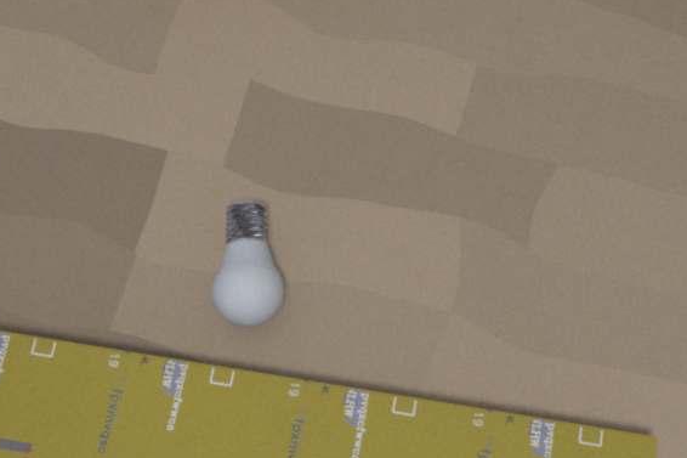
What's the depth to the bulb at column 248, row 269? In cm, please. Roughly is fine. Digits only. 39
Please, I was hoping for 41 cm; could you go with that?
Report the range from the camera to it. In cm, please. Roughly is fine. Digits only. 39
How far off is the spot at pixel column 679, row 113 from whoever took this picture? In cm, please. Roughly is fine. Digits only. 43
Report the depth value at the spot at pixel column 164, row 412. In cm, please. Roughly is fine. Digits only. 37
